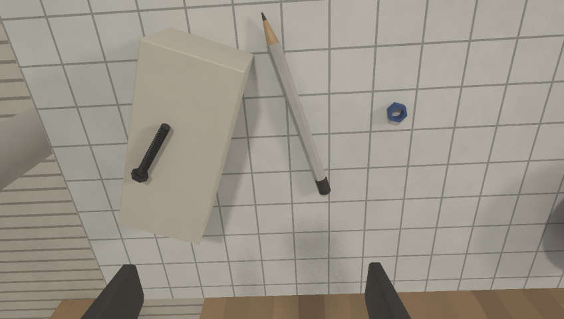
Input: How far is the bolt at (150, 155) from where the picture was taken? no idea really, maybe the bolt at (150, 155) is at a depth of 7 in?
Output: The camera is 8 in from the bolt at (150, 155).
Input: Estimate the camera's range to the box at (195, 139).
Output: Close to 8 in.
